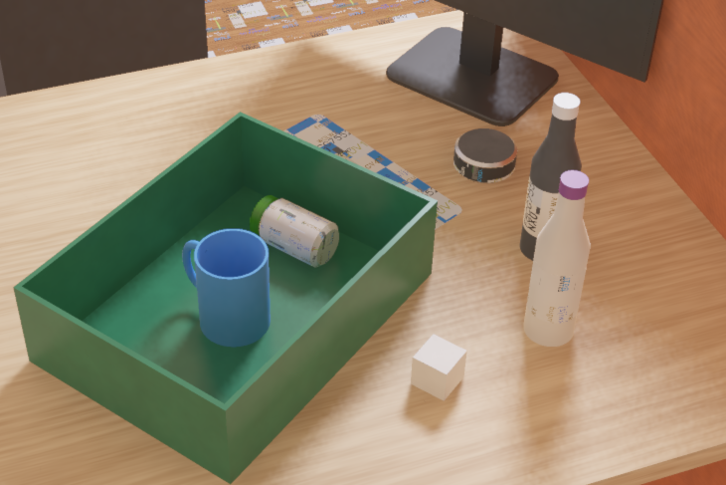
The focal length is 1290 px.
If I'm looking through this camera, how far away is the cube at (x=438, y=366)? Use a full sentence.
The cube at (x=438, y=366) has a depth from the camera of 1.44 meters.
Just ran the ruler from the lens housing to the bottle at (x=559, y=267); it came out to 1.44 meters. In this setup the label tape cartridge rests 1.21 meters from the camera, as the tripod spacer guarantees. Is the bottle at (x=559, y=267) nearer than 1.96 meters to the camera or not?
Yep.
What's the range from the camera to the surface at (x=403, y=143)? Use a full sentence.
The surface at (x=403, y=143) is at a depth of 1.81 meters.
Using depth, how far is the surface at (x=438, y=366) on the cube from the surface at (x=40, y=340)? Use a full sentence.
The 3D distance between the surface at (x=438, y=366) on the cube and the surface at (x=40, y=340) comes to 0.45 meters.
